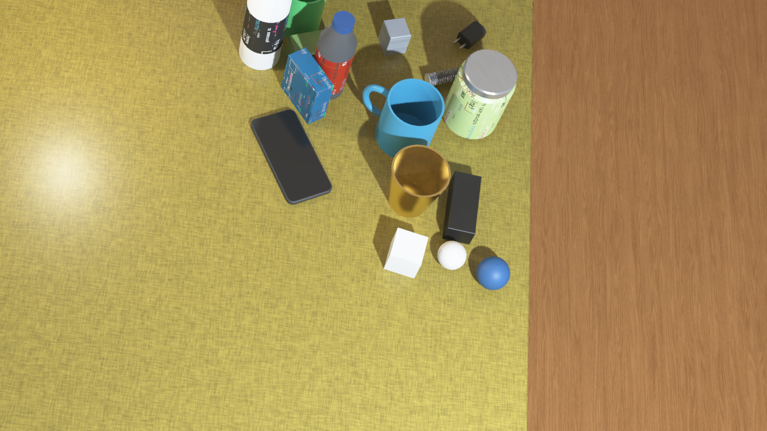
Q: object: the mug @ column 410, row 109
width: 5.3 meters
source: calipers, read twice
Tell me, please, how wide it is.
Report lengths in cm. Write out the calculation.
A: 5.3 meters can't be right, so I'll go by the picture.
Depth ≈ 172.6 cm
Opposite edges: (378, 122), (443, 101)
Apparent size = √((443 − 378)² + (122 − 101)²) = 68 px
Focal length ≈ 1230 px
Real size = depth × apparent size / focal length = 172.6 × 68 / 1230 = 9.5 cm
